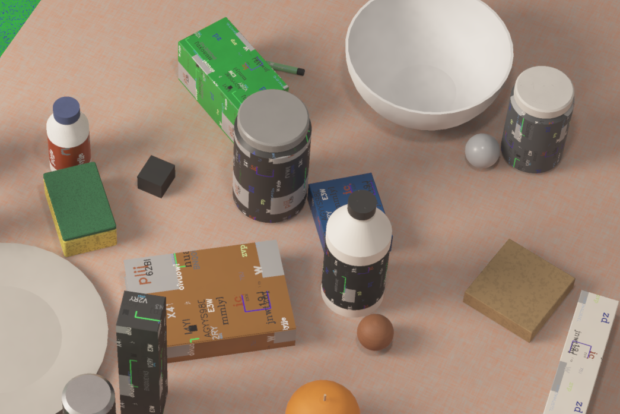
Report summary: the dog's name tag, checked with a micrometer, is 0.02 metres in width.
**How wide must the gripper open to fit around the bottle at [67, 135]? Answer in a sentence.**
The width across the bottle at [67, 135] works out to 0.05 metres.

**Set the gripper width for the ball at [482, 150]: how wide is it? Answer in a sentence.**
Width-wise, the ball at [482, 150] comes in at 0.04 metres.

